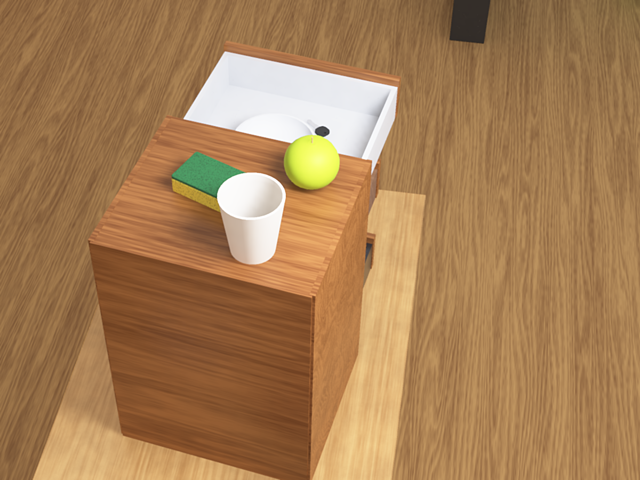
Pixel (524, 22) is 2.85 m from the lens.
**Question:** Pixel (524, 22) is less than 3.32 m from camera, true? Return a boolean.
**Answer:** True

